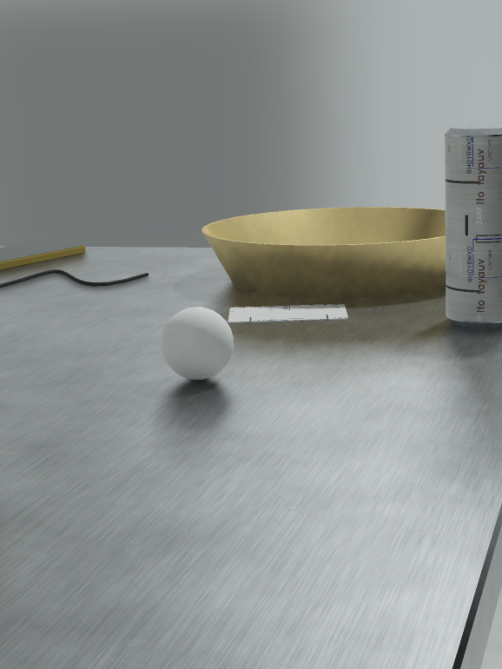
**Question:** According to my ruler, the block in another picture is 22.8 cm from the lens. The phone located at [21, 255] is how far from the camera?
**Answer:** 123.1 cm

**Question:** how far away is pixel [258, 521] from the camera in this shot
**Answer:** 53 cm

